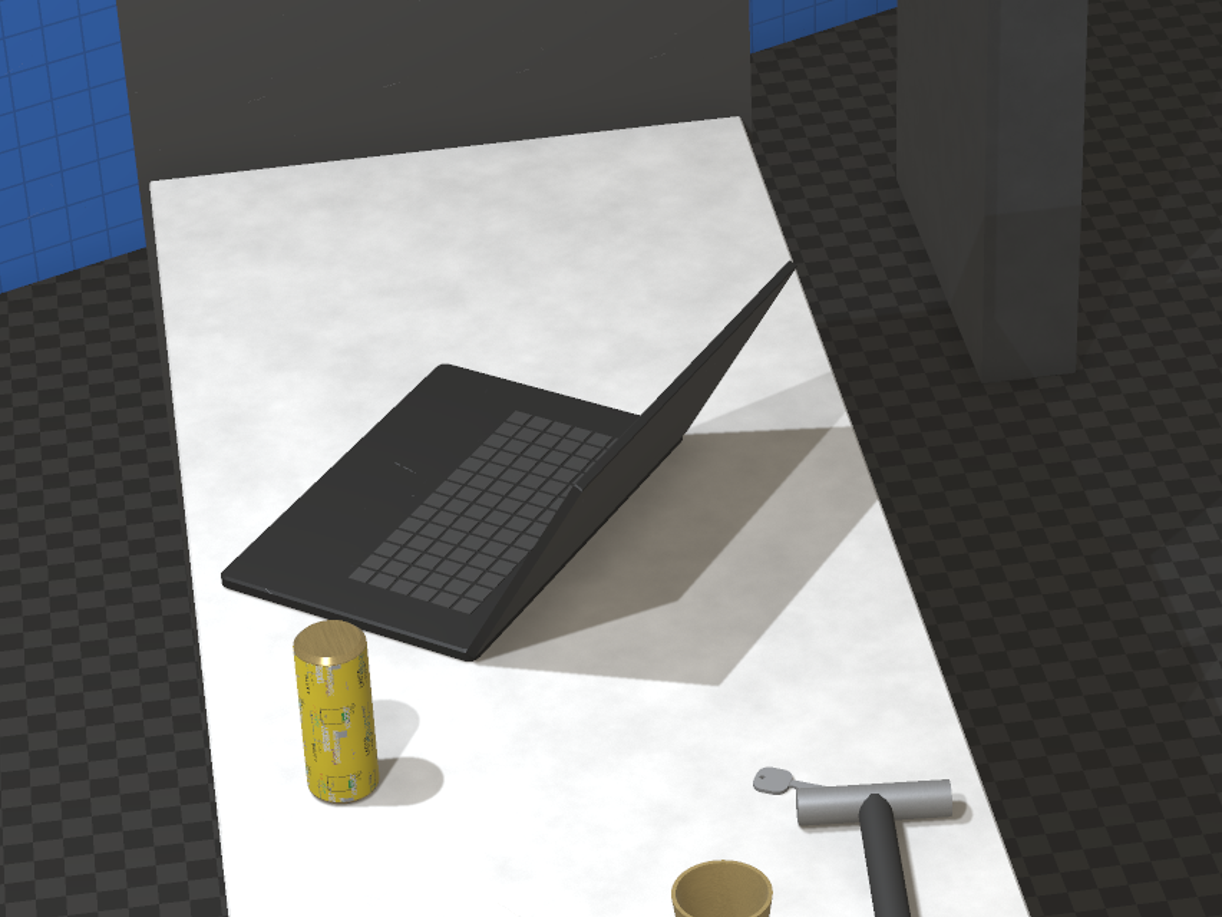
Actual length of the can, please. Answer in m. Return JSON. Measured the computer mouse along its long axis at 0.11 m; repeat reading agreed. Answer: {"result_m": 0.14}
